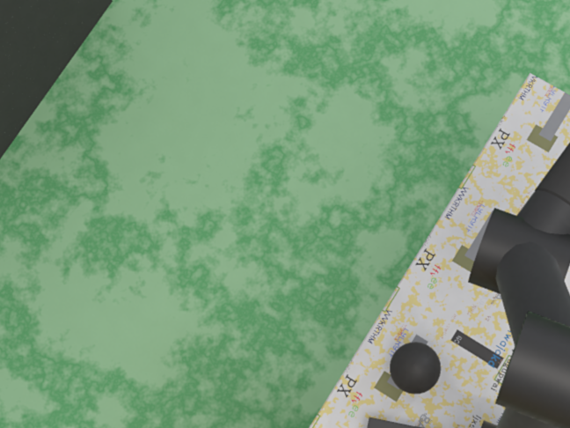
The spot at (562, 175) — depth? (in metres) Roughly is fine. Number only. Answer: 1.2
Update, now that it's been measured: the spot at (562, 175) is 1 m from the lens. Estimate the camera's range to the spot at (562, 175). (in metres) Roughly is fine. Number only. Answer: 1
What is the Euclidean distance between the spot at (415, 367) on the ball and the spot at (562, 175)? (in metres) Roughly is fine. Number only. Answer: 0.3
